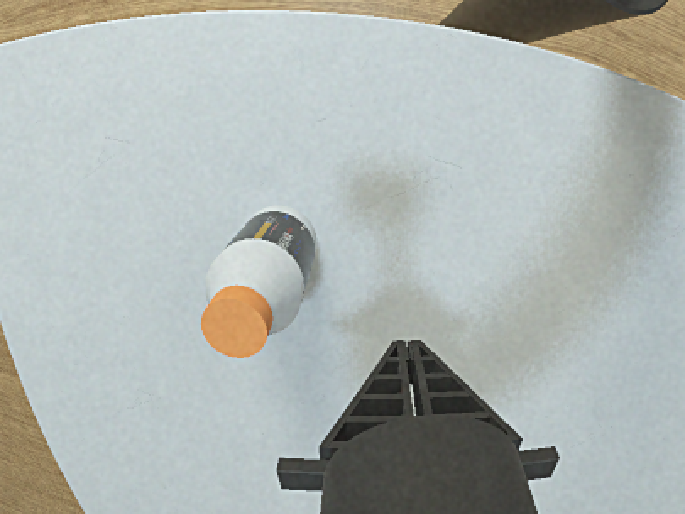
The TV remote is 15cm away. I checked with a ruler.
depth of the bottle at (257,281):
18.4cm
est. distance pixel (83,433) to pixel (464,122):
47.4cm
